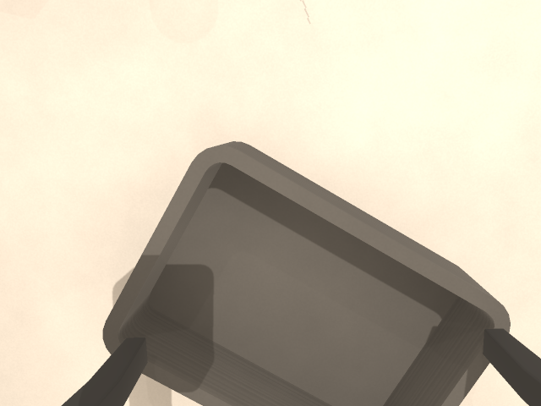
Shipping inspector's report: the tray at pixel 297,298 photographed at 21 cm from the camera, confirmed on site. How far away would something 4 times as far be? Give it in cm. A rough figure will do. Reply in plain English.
That comes to 84 cm.
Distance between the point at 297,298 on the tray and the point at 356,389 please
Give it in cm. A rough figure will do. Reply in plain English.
It comes to 5 cm.
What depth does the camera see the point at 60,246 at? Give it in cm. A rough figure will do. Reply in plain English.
It's 22 cm away.
